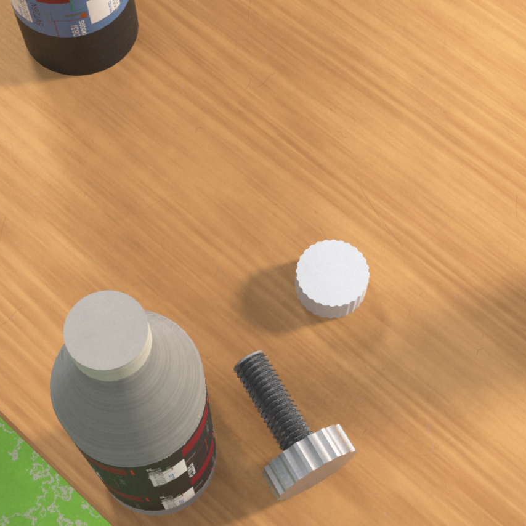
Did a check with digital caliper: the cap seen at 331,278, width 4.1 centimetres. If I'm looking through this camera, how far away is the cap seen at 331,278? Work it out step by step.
True span: about 4.1 cm (from the question)
Edge pixels: (295, 275), (367, 282)
Span in the image = sqrt((367 - 295)^2 + (282 - 275)^2) = 72 px
Focal length: about 960 px
Distance = focal length * true span / span in the image = 960 * 4.1 / 72 = 54.7 cm
